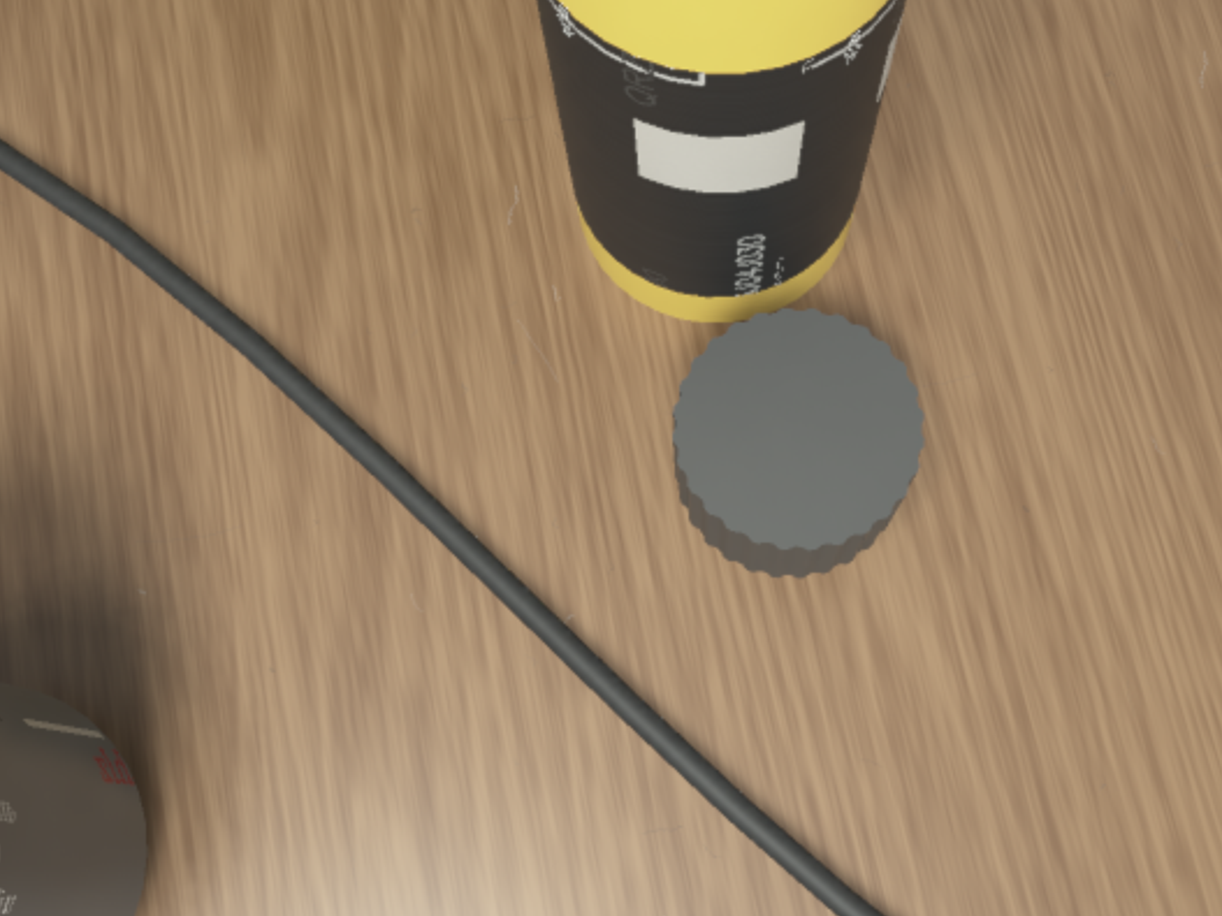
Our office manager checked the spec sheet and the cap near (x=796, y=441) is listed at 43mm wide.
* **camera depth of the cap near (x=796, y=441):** 237mm
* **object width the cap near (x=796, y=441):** 43mm
